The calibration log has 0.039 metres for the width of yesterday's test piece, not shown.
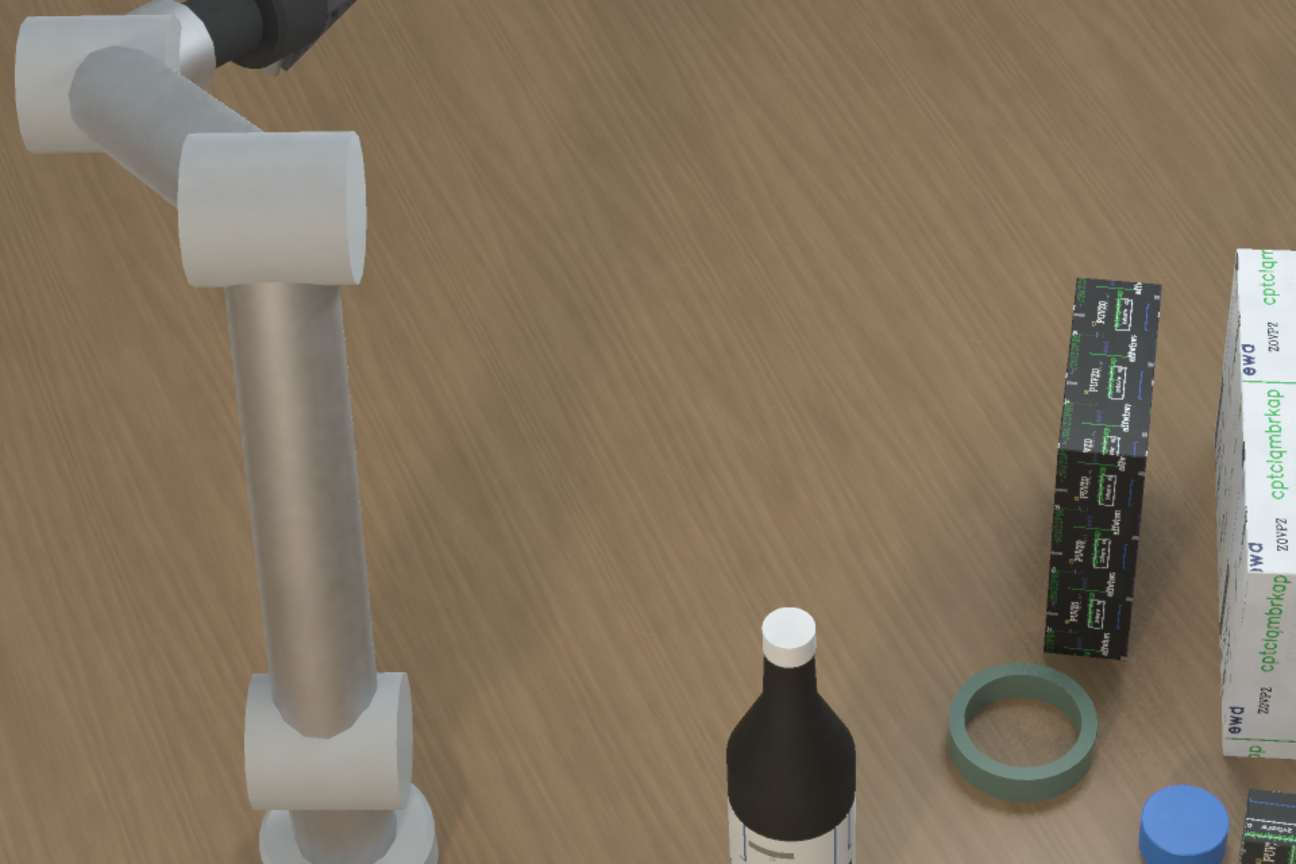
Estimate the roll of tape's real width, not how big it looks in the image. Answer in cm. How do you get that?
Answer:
Distance from the camera ≈ 221.3 cm
Edge pixels: (948, 732), (1096, 732)
Span in pixels = 1096 − 948 = 148 px
Focal length ≈ 3430 px
True span = distance from the camera × span in pixels ÷ focal length = 221.3 × 148 ÷ 3430 = 9.5 cm
